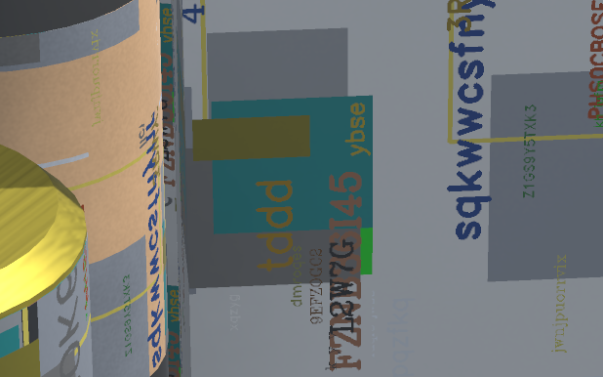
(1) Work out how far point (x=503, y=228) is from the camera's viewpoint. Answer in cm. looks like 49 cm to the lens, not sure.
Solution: 54.7 cm
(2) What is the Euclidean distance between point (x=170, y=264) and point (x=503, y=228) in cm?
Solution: 15.6 cm
